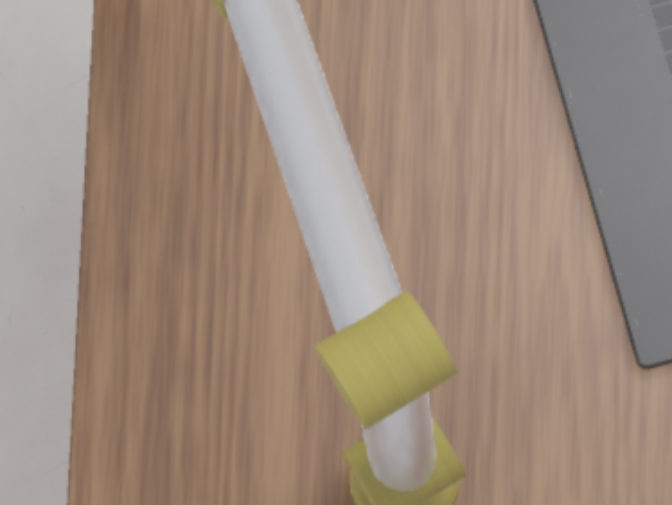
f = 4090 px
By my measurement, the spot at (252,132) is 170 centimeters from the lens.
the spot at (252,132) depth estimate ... 170 centimeters
